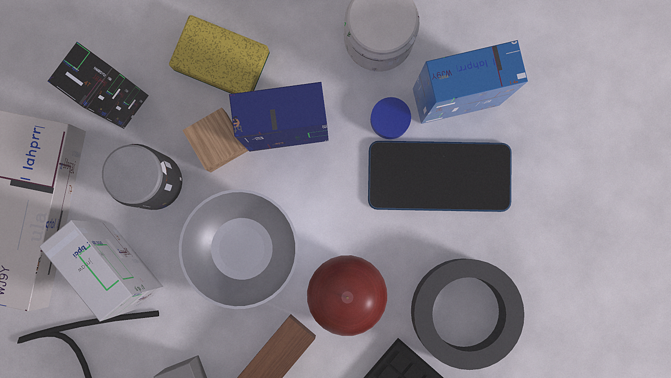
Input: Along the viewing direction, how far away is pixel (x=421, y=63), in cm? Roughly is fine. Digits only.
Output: 110
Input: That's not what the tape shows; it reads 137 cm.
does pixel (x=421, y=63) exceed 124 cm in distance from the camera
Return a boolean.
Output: true
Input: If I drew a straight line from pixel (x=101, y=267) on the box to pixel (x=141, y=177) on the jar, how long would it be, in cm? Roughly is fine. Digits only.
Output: 12
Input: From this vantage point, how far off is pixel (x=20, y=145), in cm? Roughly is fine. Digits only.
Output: 128
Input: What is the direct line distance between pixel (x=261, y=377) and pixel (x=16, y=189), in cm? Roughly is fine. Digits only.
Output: 39
